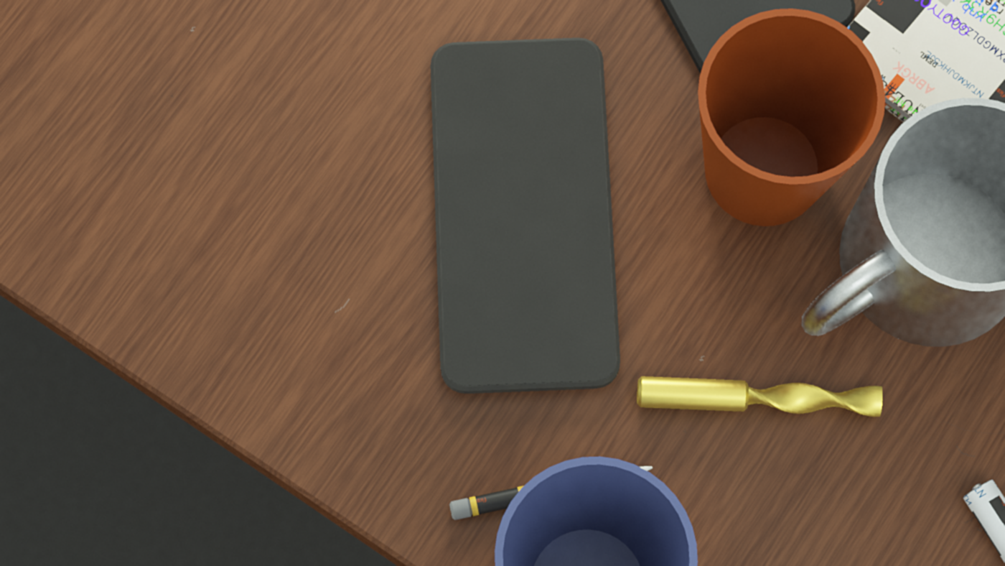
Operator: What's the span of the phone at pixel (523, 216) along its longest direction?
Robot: 157 mm
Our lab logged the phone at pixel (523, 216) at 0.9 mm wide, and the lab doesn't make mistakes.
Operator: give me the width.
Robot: About 75 mm, going by the photo. Is 0.9 mm a typo?
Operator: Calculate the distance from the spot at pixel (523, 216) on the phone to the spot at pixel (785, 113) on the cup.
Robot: 123 mm
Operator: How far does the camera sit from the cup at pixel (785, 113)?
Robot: 916 mm
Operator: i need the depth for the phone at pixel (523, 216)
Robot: 906 mm
